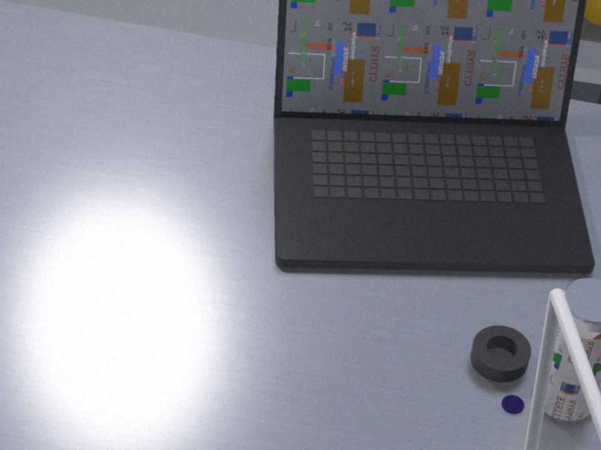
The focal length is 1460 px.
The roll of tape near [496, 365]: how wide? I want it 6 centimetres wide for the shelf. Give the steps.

Depth ≈ 148.8 cm
Edges: (472, 347), (529, 360)
Apparent size = sqrt((529 - 472)^2 + (360 - 347)^2) = 58 px
Actual size = depth * apparent size / focal length = 148.8 * 58 / 1460 = 5.9 cm
